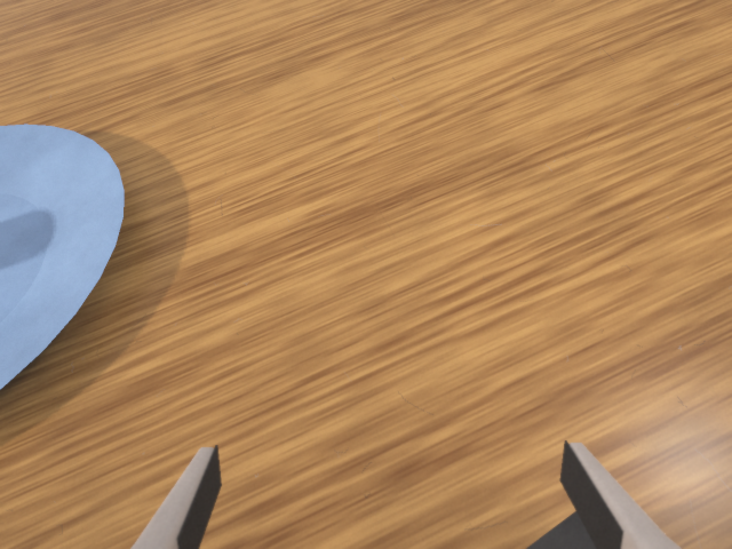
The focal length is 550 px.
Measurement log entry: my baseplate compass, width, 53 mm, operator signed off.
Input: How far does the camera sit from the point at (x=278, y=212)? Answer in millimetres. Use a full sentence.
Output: The camera sees the point at (x=278, y=212) at a depth of 331 mm.
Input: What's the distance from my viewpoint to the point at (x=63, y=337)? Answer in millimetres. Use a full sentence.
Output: The camera is separated from the point at (x=63, y=337) by 295 mm.
